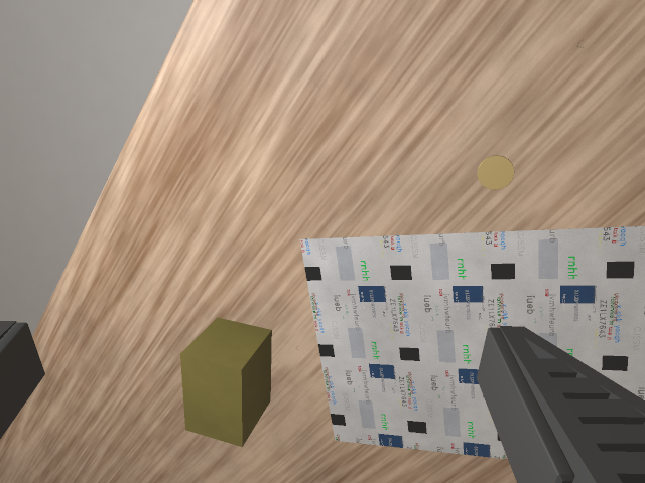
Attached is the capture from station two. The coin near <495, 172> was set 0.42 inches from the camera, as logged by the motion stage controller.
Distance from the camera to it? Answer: It looks closer to 13.2 inches, so I'd double-check that 0.42 inches.
